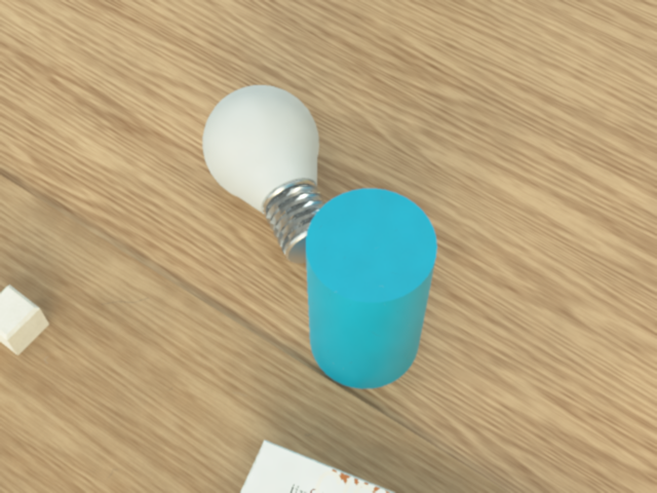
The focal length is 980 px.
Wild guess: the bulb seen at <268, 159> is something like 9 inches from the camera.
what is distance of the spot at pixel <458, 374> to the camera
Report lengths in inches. 15.9
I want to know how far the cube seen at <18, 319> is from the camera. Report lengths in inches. 15.5
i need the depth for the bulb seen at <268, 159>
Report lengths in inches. 15.9
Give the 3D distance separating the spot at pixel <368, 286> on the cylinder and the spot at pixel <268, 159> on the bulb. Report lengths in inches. 3.7
